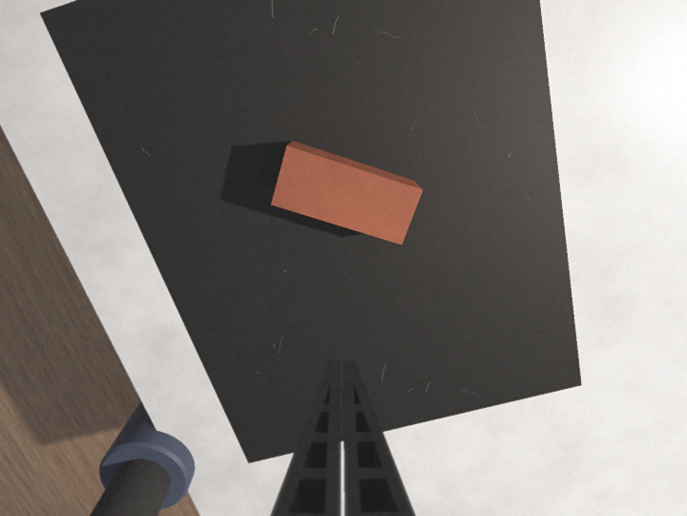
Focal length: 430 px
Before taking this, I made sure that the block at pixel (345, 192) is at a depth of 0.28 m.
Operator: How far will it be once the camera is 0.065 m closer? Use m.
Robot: 0.215 m
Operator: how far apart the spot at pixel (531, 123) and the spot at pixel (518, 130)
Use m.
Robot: 0.01 m
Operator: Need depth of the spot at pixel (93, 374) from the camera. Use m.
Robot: 1.098 m
